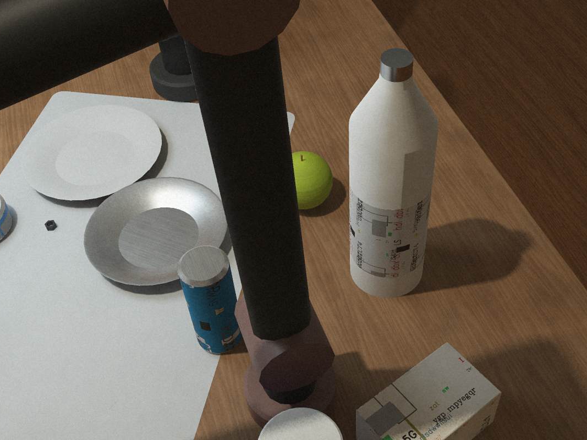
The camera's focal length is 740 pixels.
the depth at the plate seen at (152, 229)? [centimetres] 96cm
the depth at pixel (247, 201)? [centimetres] 52.1cm
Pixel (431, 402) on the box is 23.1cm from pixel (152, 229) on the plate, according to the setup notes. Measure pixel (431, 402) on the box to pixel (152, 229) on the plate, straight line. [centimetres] 23.1cm
